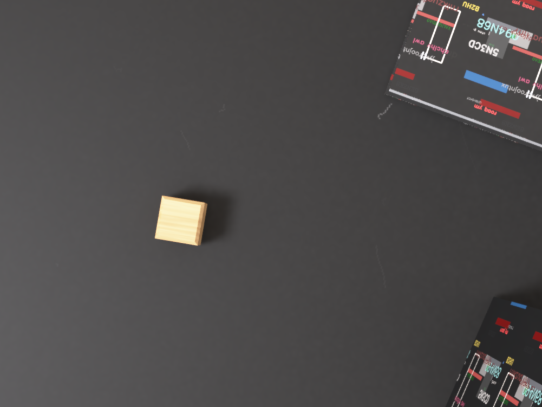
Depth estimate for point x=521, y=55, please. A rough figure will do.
17 inches
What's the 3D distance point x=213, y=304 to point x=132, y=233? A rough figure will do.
2 inches
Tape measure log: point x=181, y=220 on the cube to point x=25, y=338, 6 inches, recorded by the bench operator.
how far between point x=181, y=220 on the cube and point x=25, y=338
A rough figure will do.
6 inches
